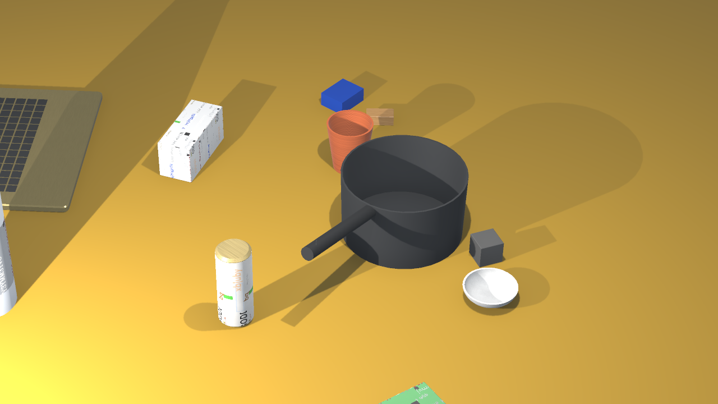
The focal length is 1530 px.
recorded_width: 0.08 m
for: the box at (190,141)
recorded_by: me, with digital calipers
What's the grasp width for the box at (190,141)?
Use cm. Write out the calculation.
Physical size: about 8.0 cm (given)
No estimate is needed, so the answer is 8.0 cm.
